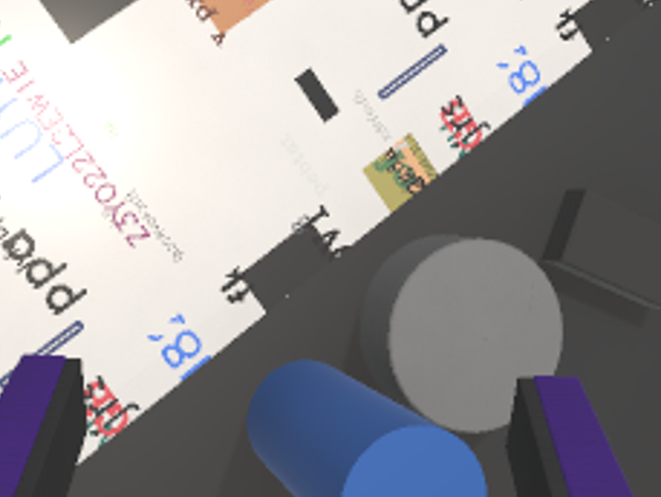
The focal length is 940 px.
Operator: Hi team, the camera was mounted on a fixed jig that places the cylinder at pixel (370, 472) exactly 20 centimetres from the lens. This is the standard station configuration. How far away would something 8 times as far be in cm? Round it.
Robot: 160 centimetres
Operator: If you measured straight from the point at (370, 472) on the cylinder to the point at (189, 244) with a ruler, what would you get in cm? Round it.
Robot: about 9 centimetres
